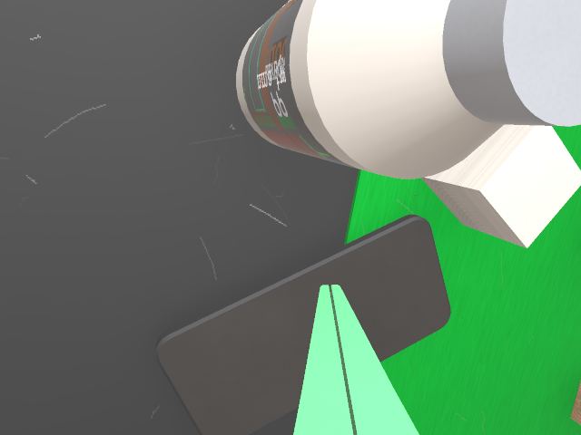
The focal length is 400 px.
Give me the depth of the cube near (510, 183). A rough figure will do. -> Somewhere near 17 centimeters.
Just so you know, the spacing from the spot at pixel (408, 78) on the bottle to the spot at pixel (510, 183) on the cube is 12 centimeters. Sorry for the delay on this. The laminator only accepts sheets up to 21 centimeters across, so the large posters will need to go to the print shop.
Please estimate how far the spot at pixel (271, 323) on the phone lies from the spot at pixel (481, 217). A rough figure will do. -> 11 centimeters
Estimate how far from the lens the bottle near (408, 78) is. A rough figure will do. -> It's 7 centimeters away.
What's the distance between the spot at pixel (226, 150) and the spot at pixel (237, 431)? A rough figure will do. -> 14 centimeters
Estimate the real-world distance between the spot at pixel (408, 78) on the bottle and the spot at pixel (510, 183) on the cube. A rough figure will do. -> It comes to 12 centimeters.
